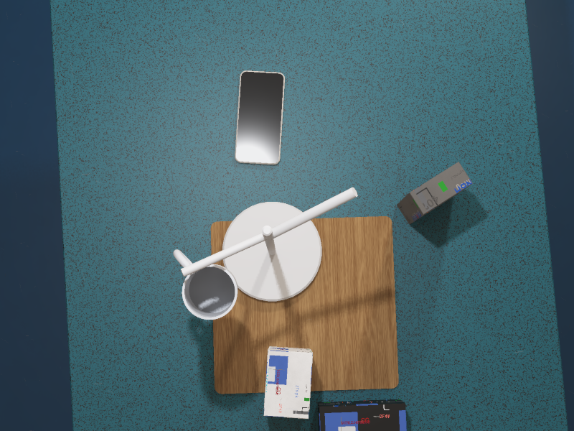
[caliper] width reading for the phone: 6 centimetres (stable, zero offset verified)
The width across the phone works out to 6 centimetres.
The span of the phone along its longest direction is 12 centimetres.
